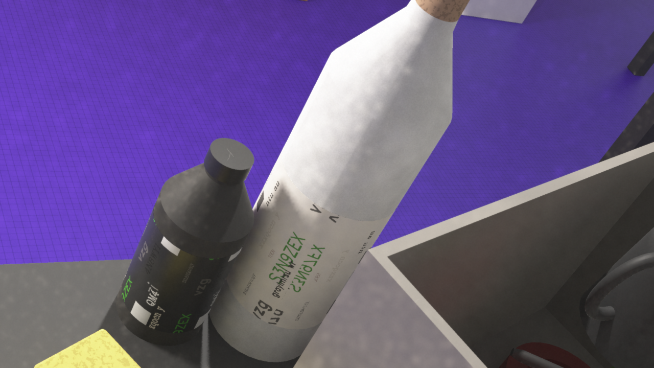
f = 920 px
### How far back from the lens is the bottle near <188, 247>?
~60.3cm

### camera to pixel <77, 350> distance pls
~58.2cm

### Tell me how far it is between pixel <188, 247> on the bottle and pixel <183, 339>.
~9.8cm

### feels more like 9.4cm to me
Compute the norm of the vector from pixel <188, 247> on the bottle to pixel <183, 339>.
~9.8cm

